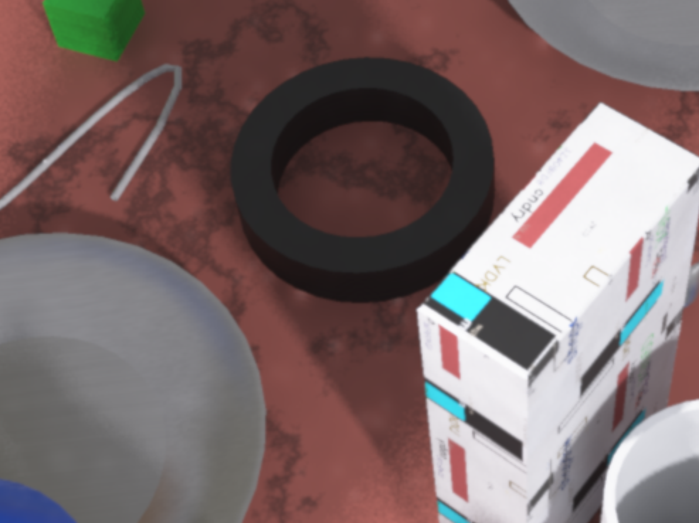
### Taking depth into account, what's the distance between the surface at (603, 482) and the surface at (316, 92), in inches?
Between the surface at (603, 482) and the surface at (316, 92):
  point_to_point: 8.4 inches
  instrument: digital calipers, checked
8.4 inches

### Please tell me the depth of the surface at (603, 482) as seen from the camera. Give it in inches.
About 23.7 inches

